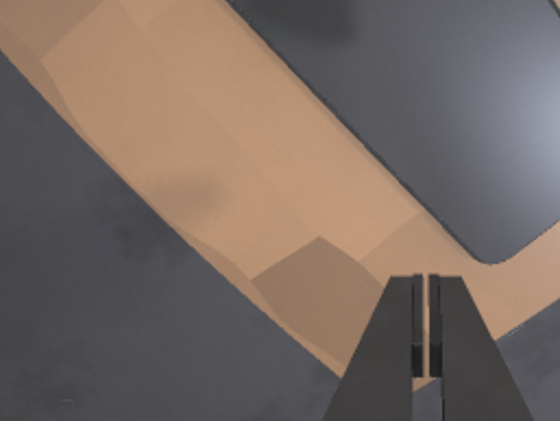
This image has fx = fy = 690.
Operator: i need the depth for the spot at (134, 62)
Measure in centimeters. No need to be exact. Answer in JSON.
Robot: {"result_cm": 20}
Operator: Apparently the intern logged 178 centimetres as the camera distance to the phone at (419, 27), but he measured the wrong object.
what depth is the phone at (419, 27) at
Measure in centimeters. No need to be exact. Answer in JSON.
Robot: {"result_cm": 19}
